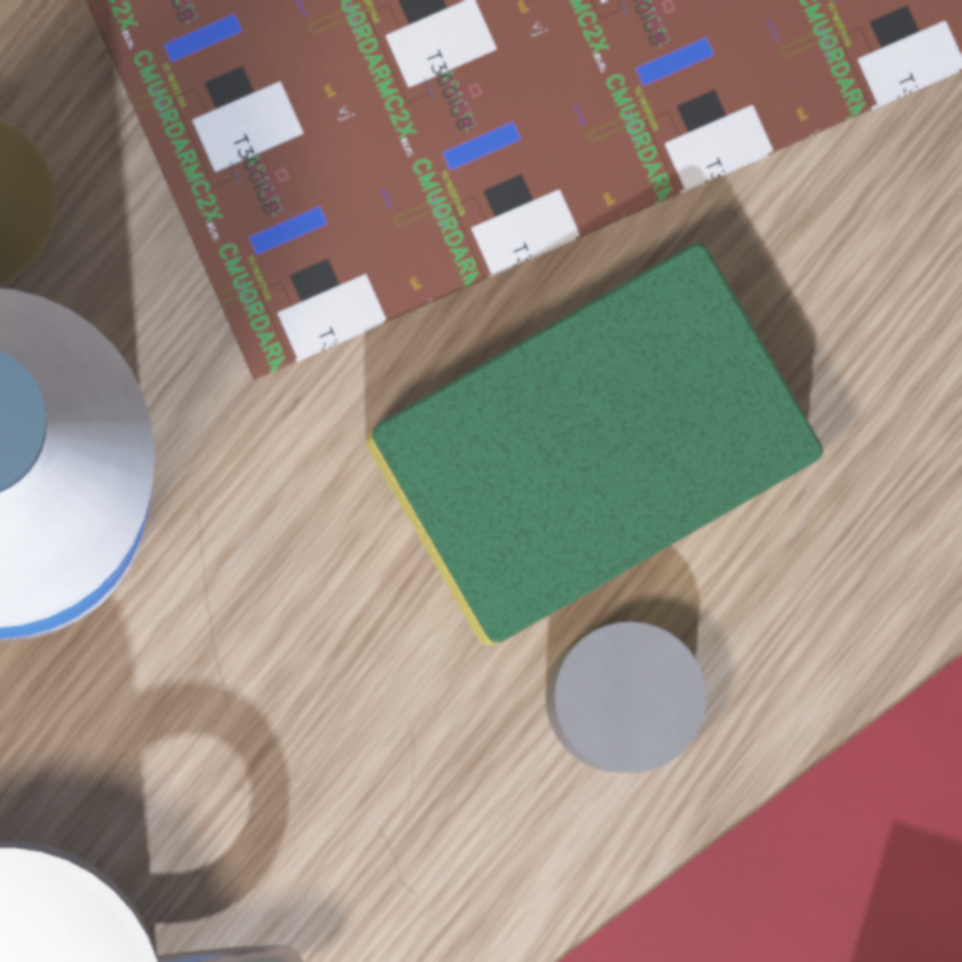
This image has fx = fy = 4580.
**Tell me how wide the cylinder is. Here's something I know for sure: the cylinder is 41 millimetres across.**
41 millimetres

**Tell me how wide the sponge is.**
64 millimetres

